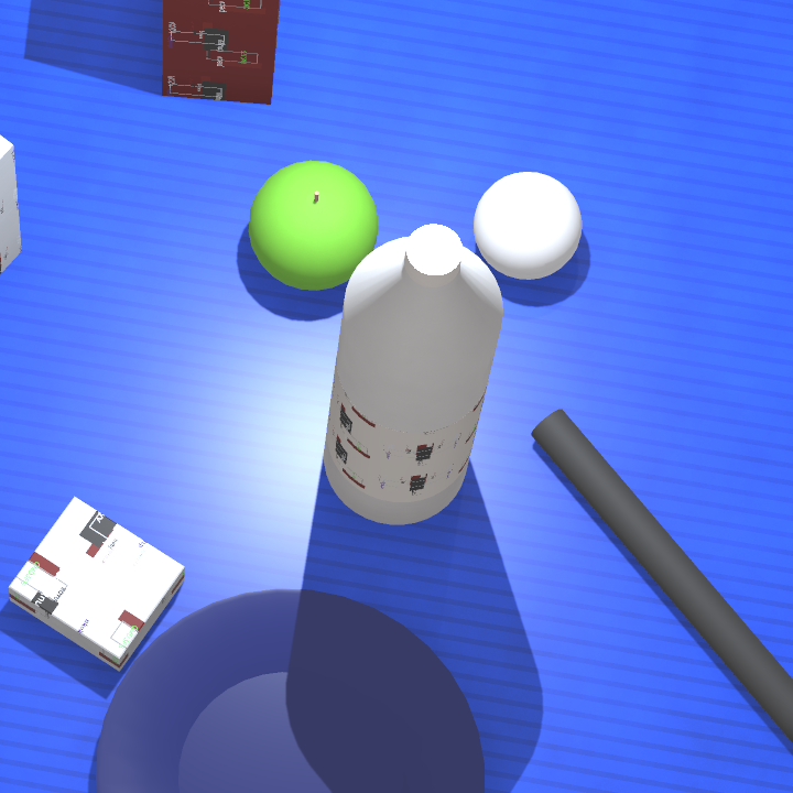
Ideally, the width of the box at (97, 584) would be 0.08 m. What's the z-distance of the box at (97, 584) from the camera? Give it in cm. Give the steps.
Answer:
Physical size ≈ 8.3 cm
Edge pixels: (39, 545), (154, 620)
Size in the image = √((154 − 39)² + (620 − 545)²) = 137 px
Focal length ≈ 3520 px
Distance from the camera = focal length × physical size ÷ size in the image = 3520 × 8.3 ÷ 137 = 213.3 cm
